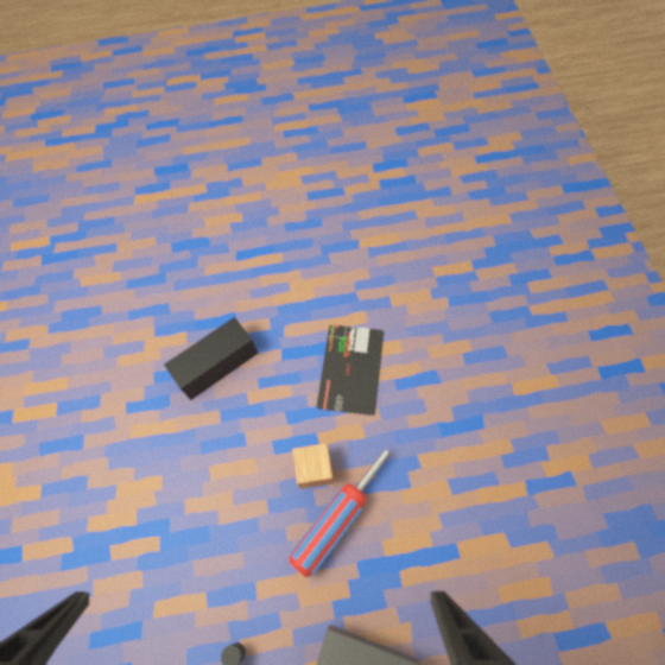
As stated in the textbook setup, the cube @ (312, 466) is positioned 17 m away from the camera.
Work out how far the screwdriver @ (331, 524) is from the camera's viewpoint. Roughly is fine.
16 inches
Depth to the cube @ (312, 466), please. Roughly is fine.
Roughly 17 inches. The 17 m figure must have the wrong number or unit.
